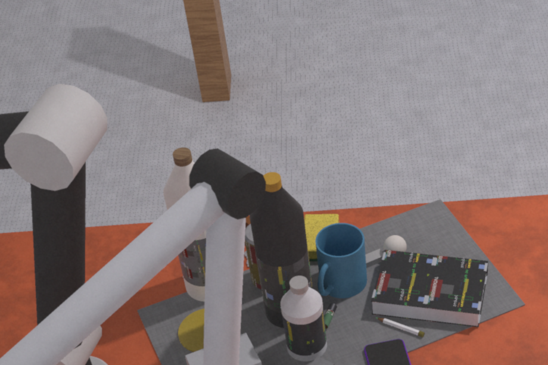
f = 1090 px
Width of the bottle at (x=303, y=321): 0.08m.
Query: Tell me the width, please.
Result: 0.08m
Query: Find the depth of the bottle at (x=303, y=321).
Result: 2.11m
